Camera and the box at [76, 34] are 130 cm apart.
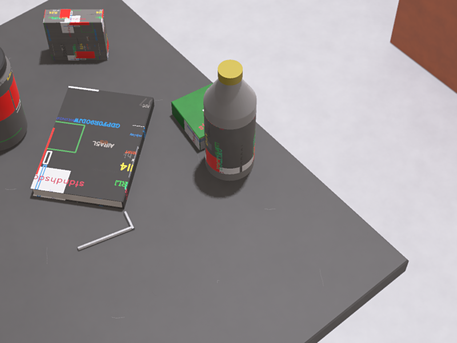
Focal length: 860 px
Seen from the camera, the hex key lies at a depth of 115 cm.
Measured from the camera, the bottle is 111 cm away.
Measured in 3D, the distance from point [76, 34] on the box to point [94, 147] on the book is 19 cm.
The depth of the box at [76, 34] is 130 cm.
